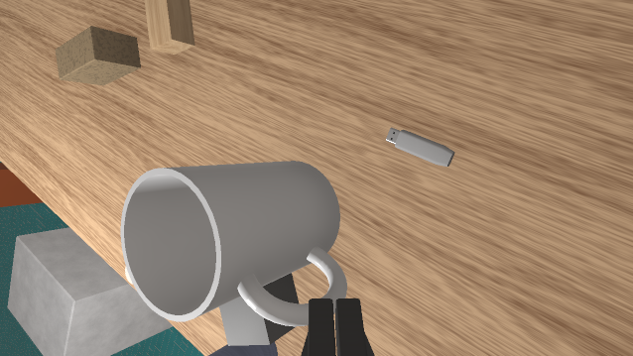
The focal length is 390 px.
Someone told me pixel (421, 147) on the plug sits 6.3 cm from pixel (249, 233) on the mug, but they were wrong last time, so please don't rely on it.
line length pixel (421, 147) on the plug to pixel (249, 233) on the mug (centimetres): 10.3
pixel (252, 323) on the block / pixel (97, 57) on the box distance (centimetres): 24.4
